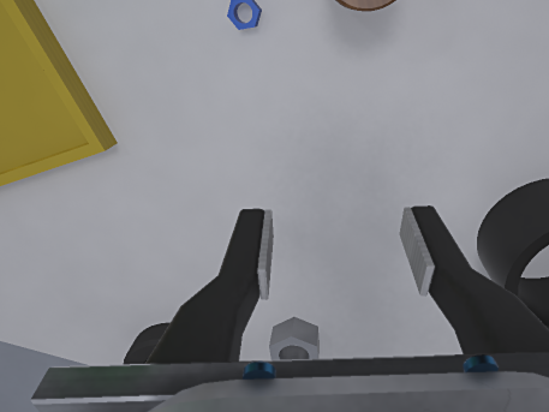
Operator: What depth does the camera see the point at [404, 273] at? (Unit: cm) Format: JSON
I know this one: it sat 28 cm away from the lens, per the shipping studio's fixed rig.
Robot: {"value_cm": 28}
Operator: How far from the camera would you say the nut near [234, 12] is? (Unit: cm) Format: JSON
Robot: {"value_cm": 20.1}
